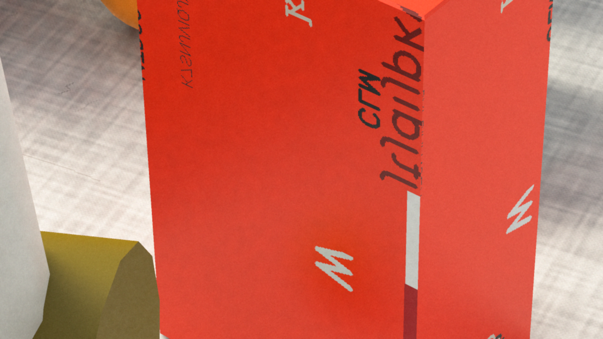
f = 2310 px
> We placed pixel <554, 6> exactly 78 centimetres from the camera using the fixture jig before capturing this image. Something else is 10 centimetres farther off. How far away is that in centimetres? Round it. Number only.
88
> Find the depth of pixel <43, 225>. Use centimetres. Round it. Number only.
69
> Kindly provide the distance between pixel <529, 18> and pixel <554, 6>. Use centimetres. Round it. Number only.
22
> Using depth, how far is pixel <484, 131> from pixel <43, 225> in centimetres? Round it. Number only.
18
